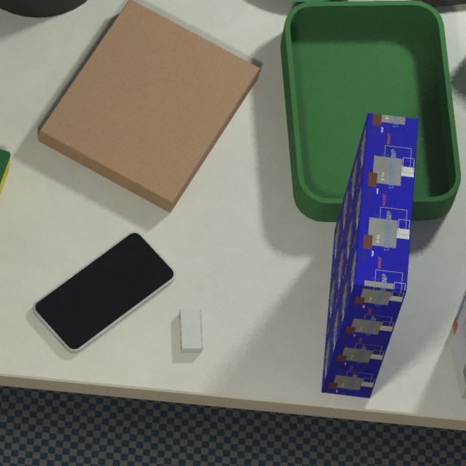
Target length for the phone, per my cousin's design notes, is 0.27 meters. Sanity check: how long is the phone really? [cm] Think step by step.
Distance ≈ 350.2 cm
Endpoints: (50, 332), (156, 252)
Size in pixels = sqrt((156 - 50)^2 + (332 - 252)^2) = 133 px
Focal length ≈ 3210 px
True size = distance * size in pixels / focal length = 350.2 * 133 / 3210 = 14.5 cm
